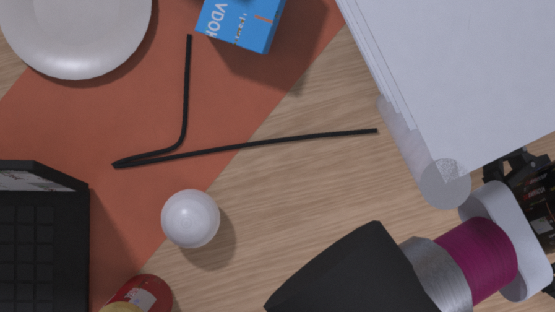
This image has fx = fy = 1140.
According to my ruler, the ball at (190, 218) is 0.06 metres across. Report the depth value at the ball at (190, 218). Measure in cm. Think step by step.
Physical span = 6.0 cm (as stated)
Opposite edges: (161, 218), (219, 218)
Span in pixels = 219 - 161 = 58 px
Distance from the camera = focal length * physical span / span in pixels = 1140 * 6.0 / 58 = 117.9 cm
